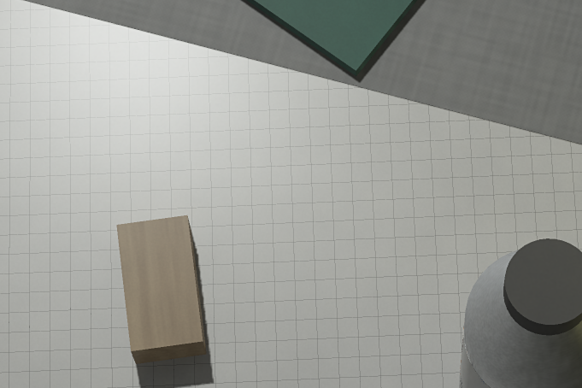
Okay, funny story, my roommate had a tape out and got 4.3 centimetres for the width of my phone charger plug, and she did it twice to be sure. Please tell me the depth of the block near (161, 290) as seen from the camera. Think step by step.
True size ≈ 2.8 cm
Endpoints: (125, 294), (197, 285)
Size in pixels = √((197 - 125)² + (294 - 285)²) = 73 px
Focal length ≈ 2510 px
Distance = focal length × true size / size in pixels = 2510 × 2.8 / 73 = 96.3 cm
